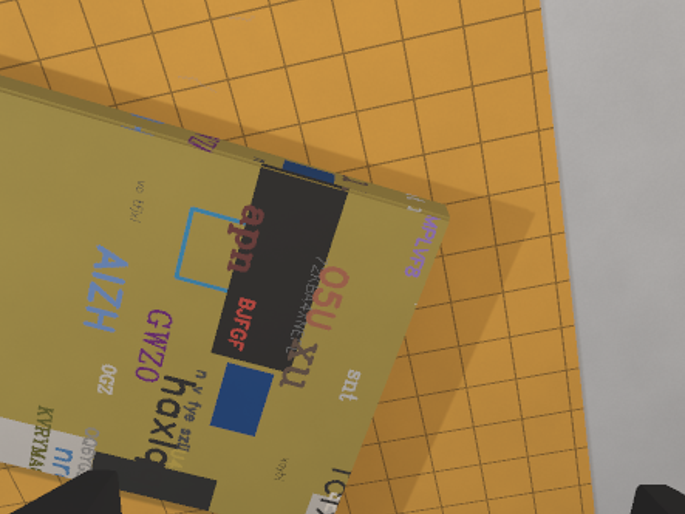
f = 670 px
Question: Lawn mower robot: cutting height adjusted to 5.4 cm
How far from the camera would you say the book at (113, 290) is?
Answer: 21.8 cm.

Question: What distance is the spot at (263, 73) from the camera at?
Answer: 20 cm.

